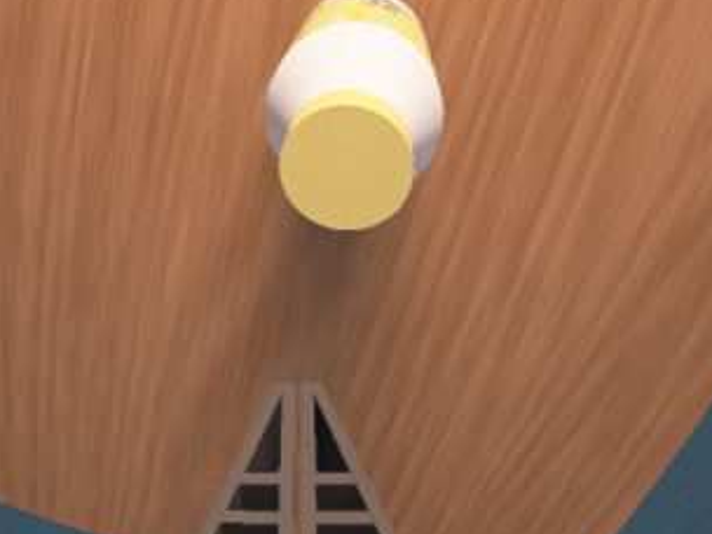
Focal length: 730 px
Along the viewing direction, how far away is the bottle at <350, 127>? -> Somewhere near 0.157 m.
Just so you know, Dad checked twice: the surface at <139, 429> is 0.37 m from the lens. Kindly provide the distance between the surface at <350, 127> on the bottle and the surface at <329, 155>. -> It comes to 0.008 m.
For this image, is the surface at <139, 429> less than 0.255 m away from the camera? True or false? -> false
